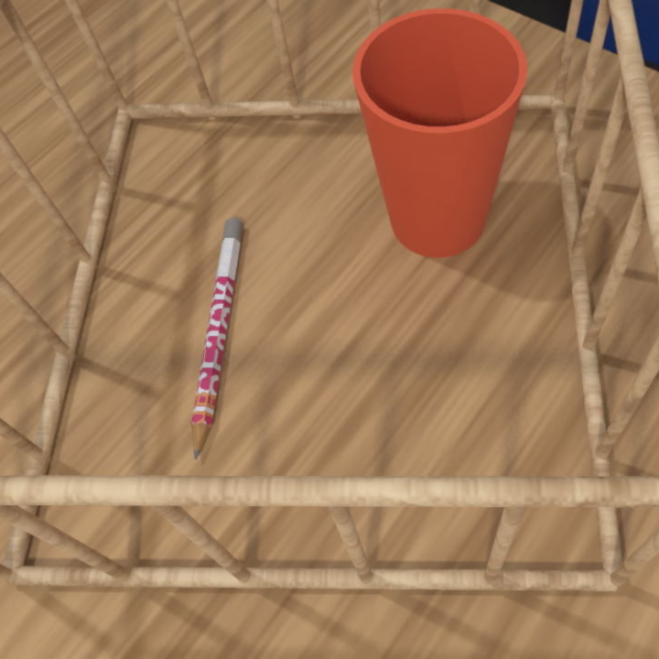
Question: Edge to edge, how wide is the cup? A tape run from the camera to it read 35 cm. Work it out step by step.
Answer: Depth = 35.0 cm (given)
Edges: (361, 109), (505, 150)
Apparent size = sqrt((505 - 361)**2 + (150 - 109)**2) = 150 px
Focal length ~ 760 px
Real size = depth * apparent size / focal length = 35.0 * 150 / 760 = 6.9 cm
